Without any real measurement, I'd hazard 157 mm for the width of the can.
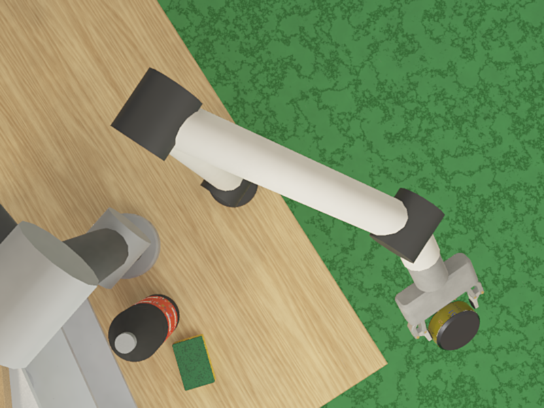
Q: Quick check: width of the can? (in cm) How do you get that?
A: Distance ≈ 108.4 cm
Edge pixels: (435, 341), (473, 310)
Size in pixels = √((473 - 435)² + (341 - 310)²) = 49 px
Focal length ≈ 660 px
Actual size = distance · size in pixels / focal length = 108.4 · 49 / 660 = 8.0 cm
